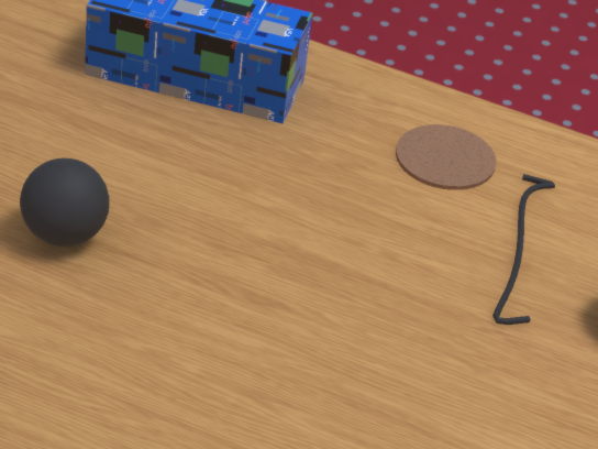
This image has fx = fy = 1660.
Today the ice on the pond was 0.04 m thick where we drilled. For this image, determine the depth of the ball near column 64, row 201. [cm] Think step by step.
Real size ≈ 6.5 cm
Edges: (20, 202), (109, 202)
Apparent size = 109 − 20 = 89 px
Depth = focal length × real size ÷ apparent size = 1660 × 6.5 ÷ 89 = 121.2 cm
